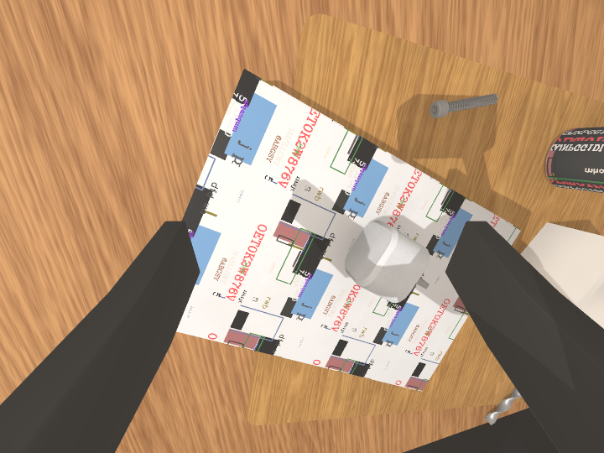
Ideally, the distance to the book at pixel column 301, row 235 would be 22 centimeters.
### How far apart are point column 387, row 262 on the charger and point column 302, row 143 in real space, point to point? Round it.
9 centimeters

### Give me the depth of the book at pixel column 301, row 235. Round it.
19 centimeters

